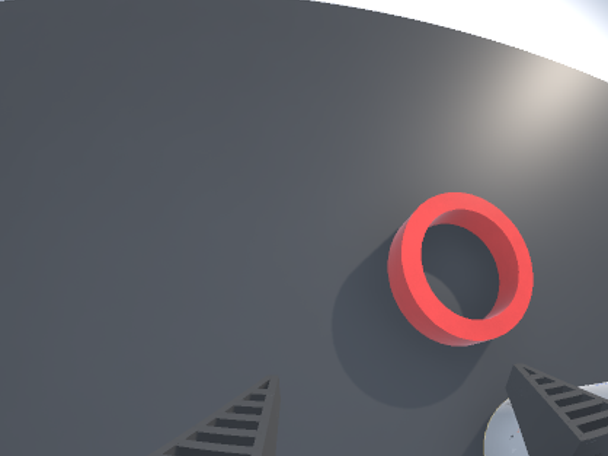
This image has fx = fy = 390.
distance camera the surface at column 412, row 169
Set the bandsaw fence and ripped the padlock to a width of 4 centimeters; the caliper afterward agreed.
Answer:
29 centimeters
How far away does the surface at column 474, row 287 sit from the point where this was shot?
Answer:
25 centimeters
